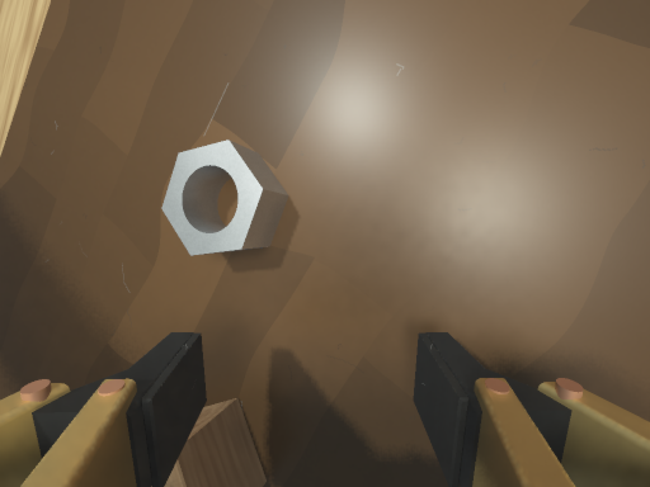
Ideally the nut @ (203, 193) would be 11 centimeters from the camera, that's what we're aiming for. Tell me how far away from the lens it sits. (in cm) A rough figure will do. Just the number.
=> 13
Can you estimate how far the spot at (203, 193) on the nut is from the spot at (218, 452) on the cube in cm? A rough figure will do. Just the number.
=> 10
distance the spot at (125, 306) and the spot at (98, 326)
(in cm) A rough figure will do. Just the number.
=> 2
